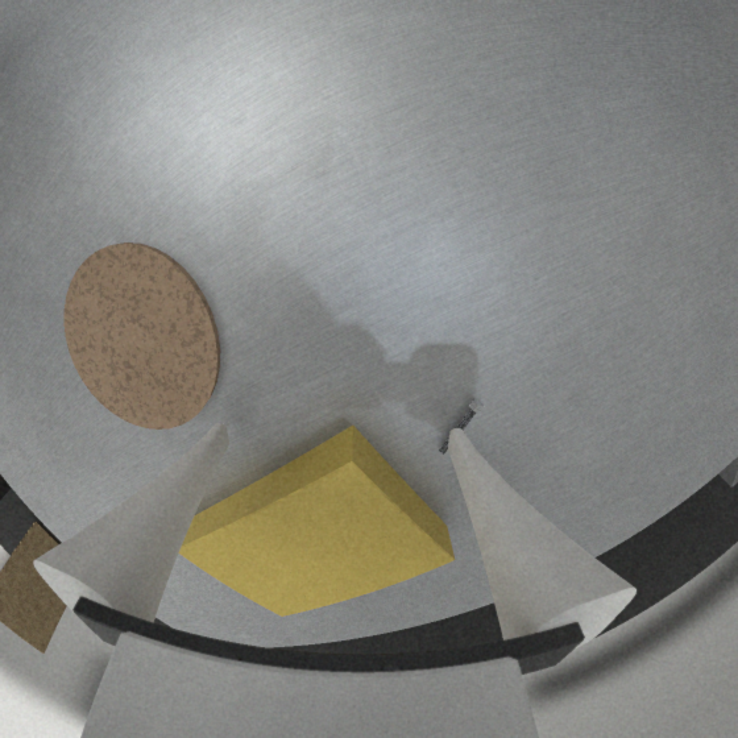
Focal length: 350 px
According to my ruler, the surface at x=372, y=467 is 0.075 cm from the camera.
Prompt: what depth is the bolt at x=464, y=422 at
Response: 16 cm.

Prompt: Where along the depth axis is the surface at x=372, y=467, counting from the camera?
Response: I think there's been a mix-up: it looks like 15.3 cm, not 0.075 cm.

